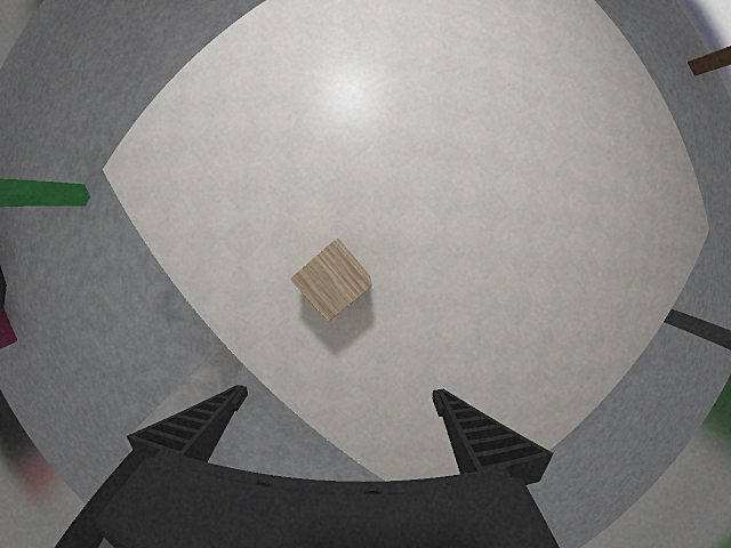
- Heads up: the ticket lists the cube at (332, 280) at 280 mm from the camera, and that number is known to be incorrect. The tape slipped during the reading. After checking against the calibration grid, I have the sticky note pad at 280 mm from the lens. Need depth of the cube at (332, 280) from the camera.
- 245 mm
